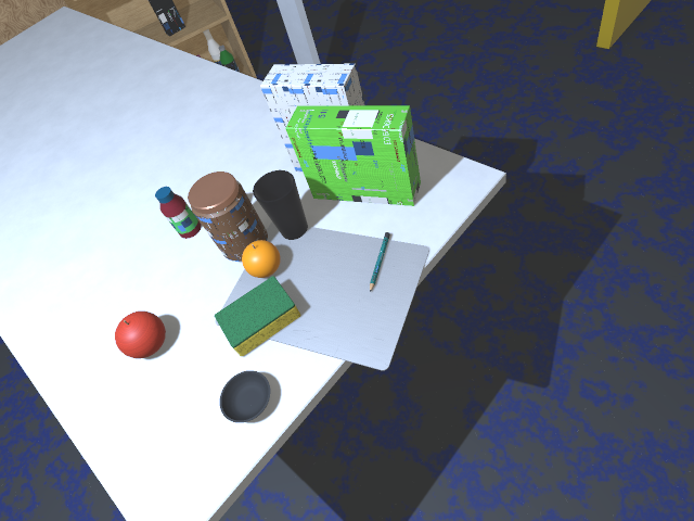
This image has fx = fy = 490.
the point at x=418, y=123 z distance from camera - 199.1cm
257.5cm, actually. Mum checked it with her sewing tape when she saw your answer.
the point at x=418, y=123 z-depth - 257.5cm
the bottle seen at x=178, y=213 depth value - 114.6cm
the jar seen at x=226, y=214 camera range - 99.5cm
